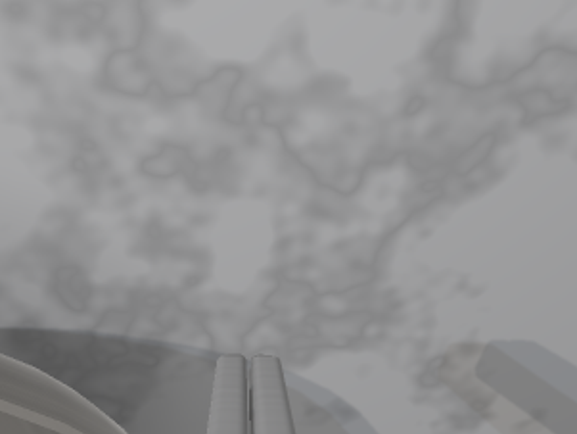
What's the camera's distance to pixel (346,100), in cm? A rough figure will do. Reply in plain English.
Close to 15 cm.
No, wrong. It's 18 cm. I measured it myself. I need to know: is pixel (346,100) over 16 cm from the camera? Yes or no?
Yes
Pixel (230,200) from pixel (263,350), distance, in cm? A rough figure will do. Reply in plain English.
Straight line: 6 cm.
